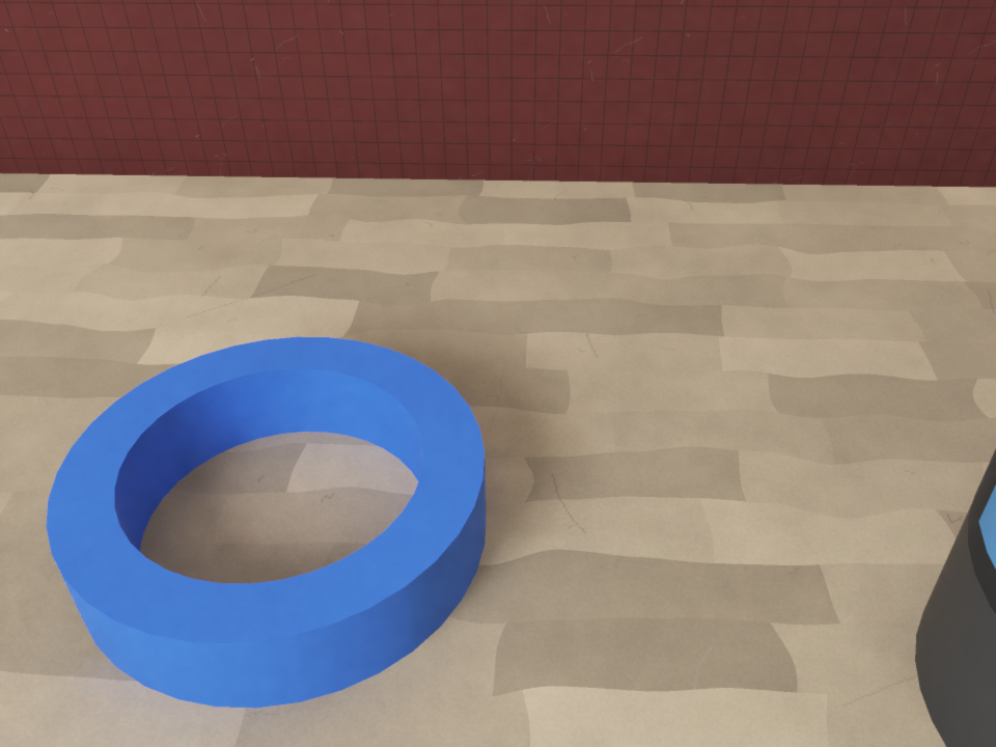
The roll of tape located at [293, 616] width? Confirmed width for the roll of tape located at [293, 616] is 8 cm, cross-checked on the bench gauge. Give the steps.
Physical size ≈ 8.0 cm (as stated)
There's nothing to calculate: the width is 8.0 cm.
